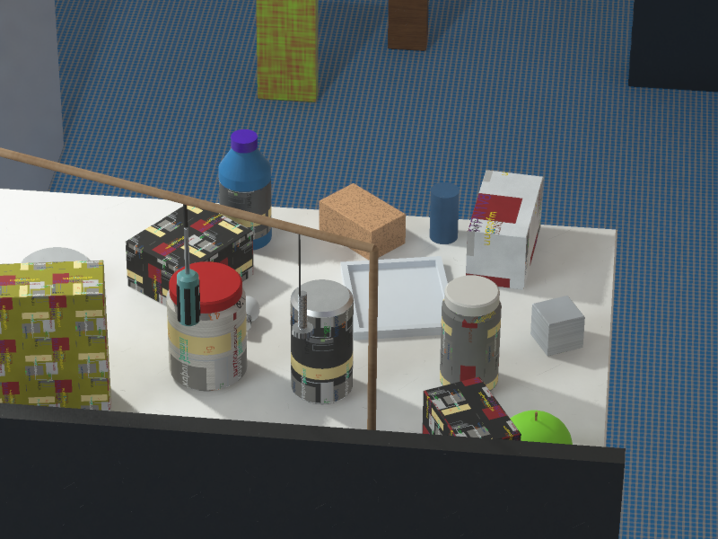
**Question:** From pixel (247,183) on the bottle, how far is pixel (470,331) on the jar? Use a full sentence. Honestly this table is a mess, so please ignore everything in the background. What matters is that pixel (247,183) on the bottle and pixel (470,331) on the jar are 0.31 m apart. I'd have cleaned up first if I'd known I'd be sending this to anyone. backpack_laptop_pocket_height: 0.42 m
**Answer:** A string stretched from pixel (247,183) on the bottle to pixel (470,331) on the jar would measure 0.31 m.

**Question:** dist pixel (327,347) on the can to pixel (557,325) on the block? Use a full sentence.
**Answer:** The 3D distance between pixel (327,347) on the can and pixel (557,325) on the block comes to 0.23 m.

